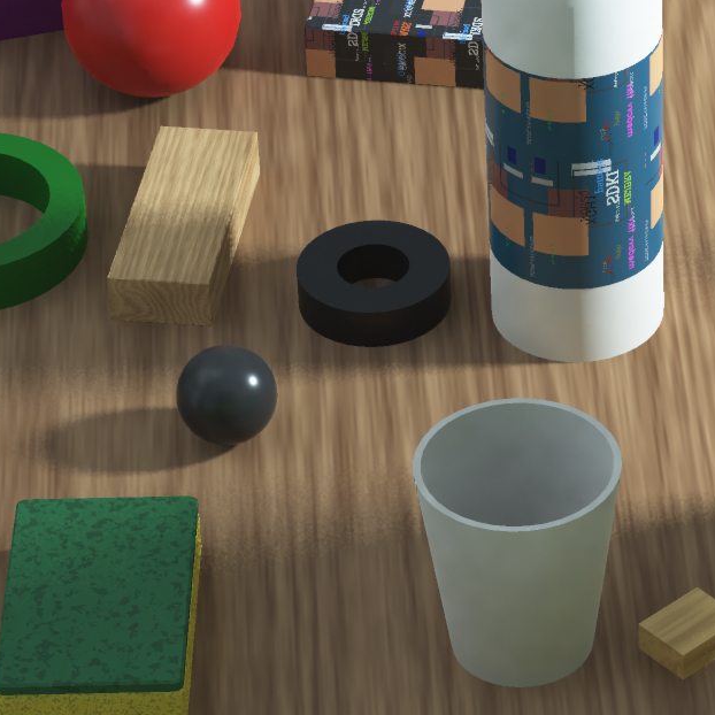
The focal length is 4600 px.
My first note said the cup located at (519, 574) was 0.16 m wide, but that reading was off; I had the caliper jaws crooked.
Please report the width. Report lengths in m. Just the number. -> 0.07
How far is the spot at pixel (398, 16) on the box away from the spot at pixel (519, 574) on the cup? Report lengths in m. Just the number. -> 0.45
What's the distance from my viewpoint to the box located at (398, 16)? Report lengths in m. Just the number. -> 2.17
